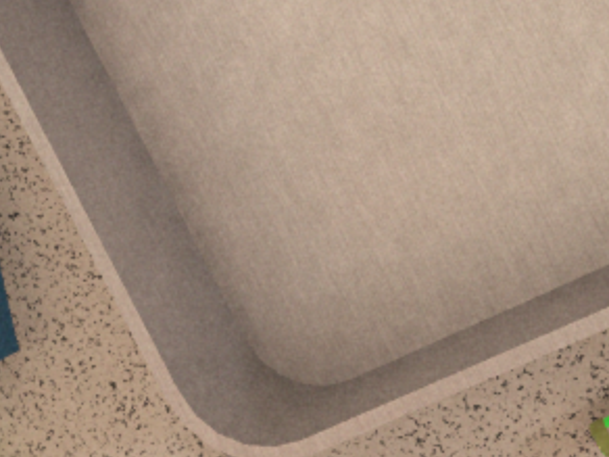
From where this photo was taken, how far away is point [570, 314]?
~0.36 metres
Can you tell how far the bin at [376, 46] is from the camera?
~0.417 metres
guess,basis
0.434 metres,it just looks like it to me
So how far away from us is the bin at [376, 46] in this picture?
~0.417 metres
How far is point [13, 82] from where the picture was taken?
~0.391 metres
